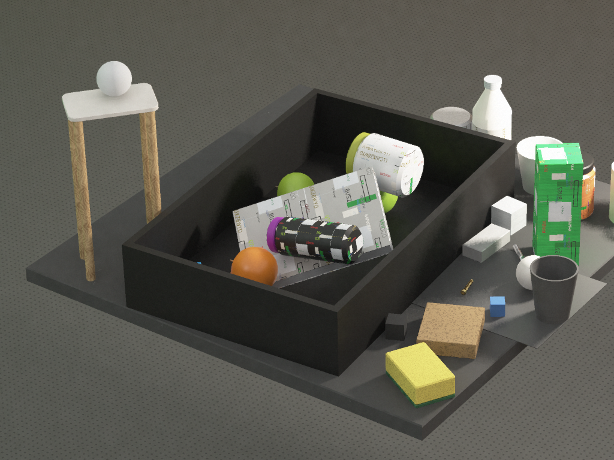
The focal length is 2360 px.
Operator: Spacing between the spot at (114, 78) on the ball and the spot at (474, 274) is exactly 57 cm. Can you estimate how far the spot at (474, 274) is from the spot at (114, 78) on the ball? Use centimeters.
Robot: 57 cm.
